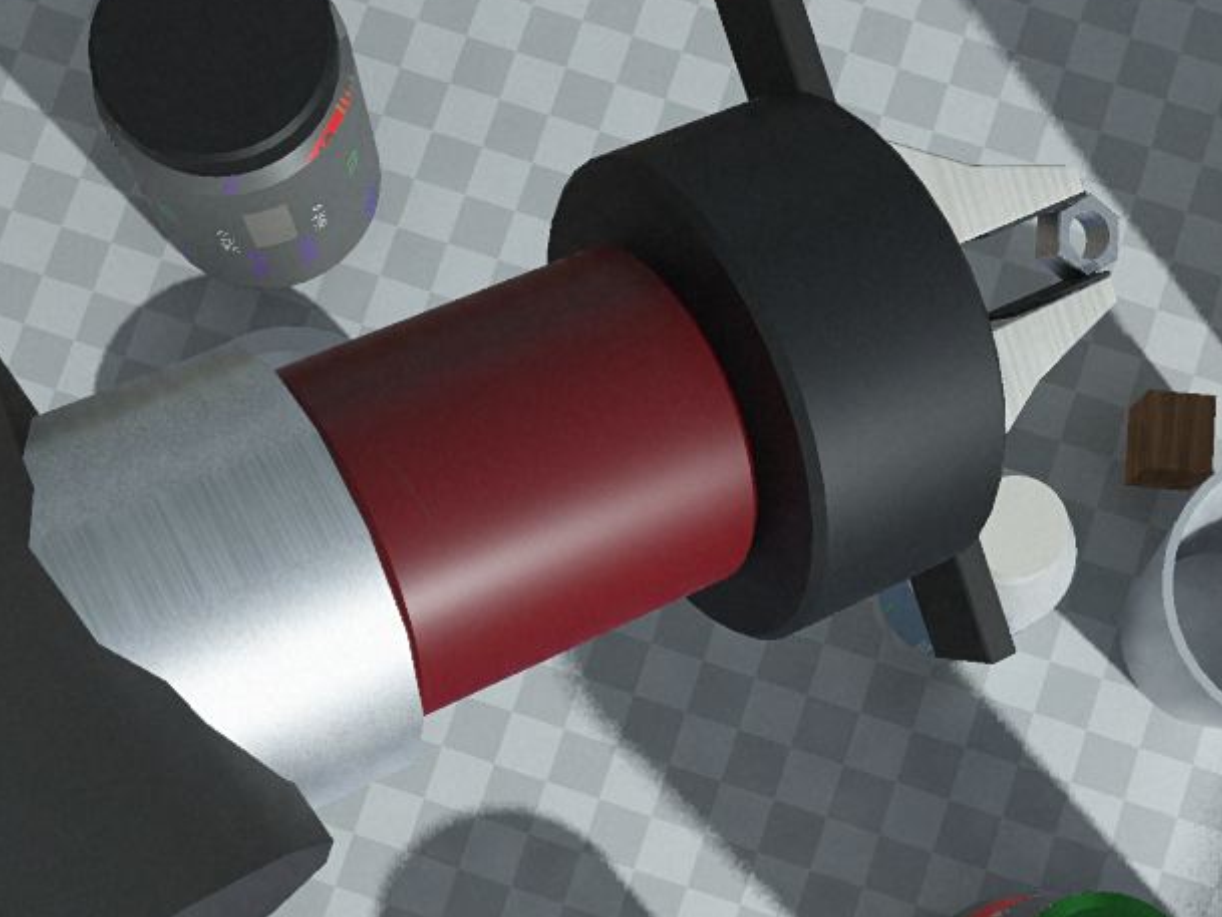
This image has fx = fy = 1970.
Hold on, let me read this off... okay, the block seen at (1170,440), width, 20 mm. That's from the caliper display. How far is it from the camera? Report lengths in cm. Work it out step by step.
Actual size ≈ 2.0 cm (as stated)
Edges: (1129, 437), (1213, 442)
Size in pixels = √((1213 - 1129)² + (442 - 437)²) = 84 px
Depth = focal length · actual size / size in pixels = 1970 · 2.0 / 84 = 46.9 cm
